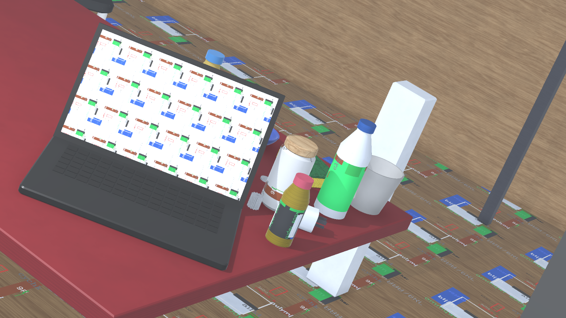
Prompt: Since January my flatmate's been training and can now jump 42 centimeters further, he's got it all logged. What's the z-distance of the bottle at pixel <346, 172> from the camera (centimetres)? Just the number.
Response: 220

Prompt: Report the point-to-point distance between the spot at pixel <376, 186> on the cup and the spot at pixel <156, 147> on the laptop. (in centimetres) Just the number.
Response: 41

